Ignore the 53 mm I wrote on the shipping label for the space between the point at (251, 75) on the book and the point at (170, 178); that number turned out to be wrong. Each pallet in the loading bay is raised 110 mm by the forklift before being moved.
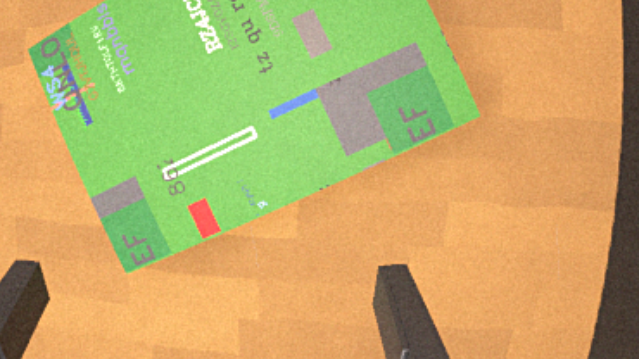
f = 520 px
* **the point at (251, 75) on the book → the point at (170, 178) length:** 61 mm.
